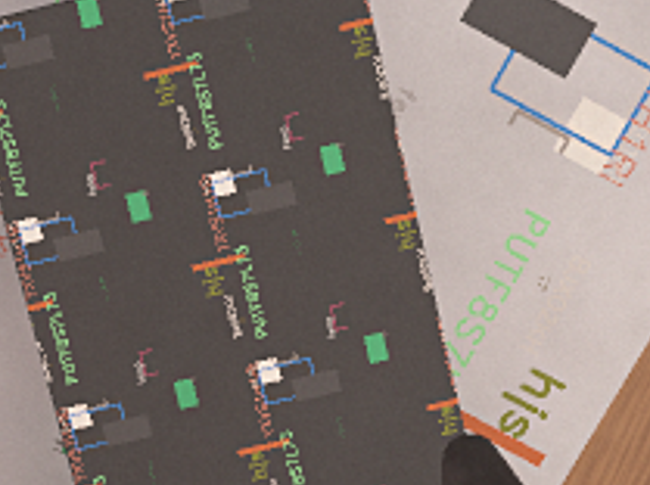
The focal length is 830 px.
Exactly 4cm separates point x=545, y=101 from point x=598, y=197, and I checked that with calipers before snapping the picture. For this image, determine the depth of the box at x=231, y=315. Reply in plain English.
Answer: Depth: 25.1cm.
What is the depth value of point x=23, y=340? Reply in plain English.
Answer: The depth is 29.3cm.
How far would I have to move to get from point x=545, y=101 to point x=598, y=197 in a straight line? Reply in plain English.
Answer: Straight line: 4cm.
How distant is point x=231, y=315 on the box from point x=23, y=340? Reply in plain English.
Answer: Straight line: 9.2cm.
